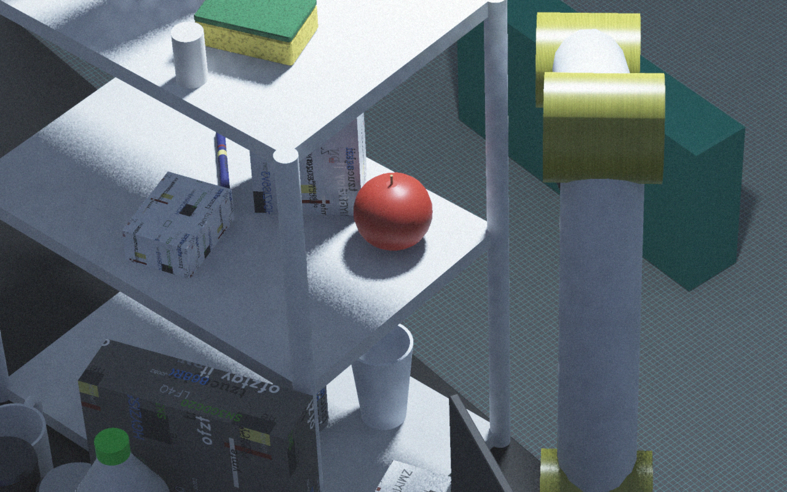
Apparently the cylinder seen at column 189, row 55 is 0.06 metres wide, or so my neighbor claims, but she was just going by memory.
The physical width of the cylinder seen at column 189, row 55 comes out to 0.03 metres.
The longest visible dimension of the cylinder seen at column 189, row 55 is 0.06 metres.
